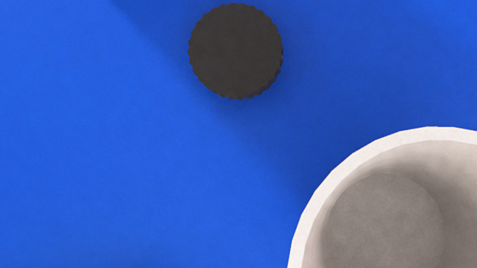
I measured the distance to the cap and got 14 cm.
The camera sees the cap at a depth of 14 cm.
